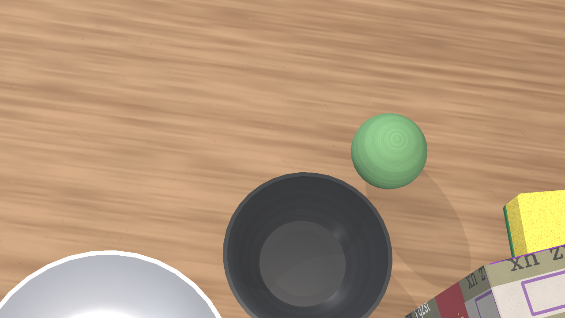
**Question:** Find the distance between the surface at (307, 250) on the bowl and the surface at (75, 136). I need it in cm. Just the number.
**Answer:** 19.4

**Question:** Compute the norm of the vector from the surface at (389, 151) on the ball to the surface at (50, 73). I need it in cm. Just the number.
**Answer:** 26.5

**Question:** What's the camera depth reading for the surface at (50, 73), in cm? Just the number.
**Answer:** 74.5

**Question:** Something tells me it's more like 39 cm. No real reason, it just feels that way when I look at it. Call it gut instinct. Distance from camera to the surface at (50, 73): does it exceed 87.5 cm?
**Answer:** No.

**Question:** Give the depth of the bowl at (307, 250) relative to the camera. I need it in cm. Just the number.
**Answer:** 72.1

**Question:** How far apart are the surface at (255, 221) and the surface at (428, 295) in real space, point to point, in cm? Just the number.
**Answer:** 14.1

